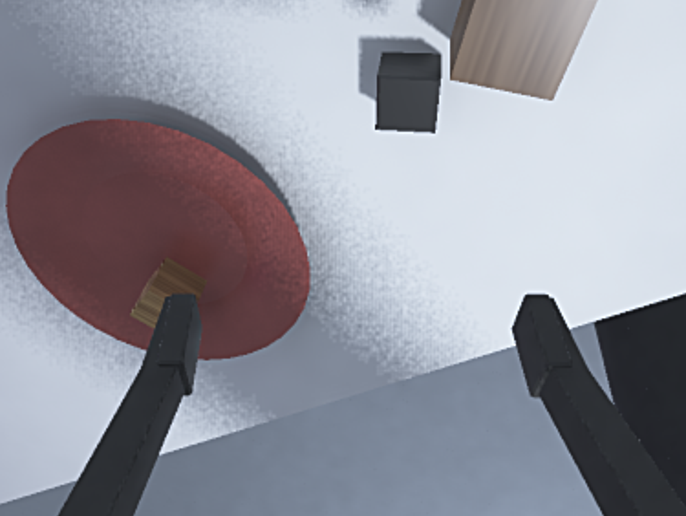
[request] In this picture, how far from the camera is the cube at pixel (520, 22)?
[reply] Approximately 18.8 cm.
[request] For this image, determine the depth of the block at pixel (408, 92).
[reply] I'd estimate 22 cm.
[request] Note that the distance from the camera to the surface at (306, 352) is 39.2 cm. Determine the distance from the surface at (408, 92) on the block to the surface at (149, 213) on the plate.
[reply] Straight line: 16.4 cm.
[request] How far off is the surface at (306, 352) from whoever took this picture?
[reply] That's 39.2 cm.
